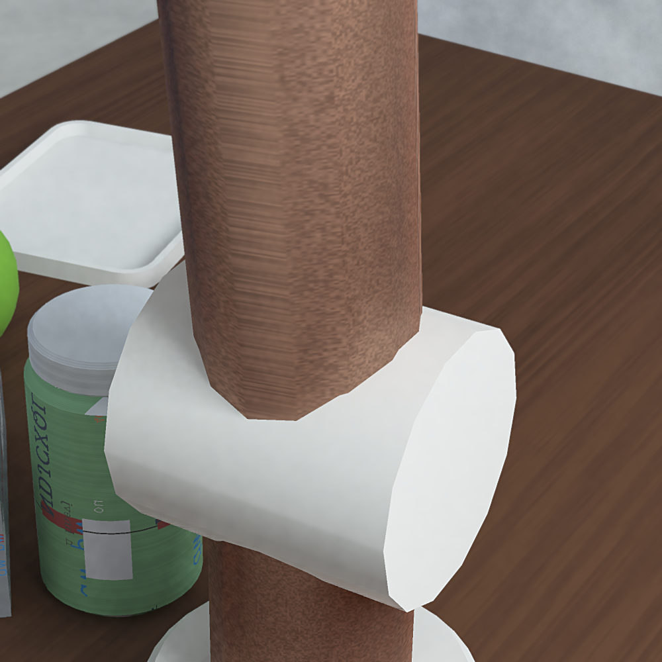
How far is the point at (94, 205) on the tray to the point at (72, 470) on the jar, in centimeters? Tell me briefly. approx 35.2 cm
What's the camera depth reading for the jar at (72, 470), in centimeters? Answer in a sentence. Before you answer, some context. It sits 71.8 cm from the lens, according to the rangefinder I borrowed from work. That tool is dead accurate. That's 71.8 cm.
